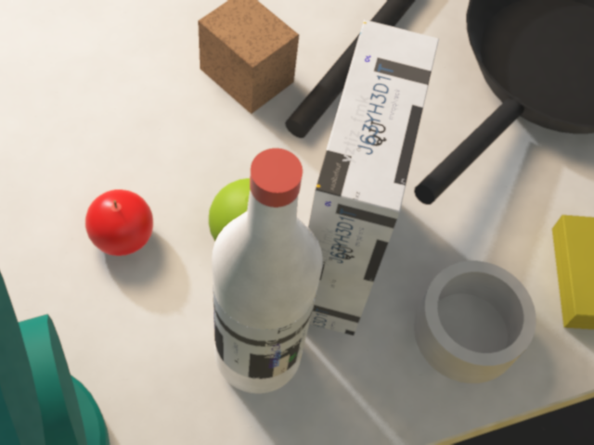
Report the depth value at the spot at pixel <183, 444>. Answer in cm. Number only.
70
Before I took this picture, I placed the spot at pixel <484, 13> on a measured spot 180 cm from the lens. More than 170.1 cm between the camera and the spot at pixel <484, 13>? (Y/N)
Y.
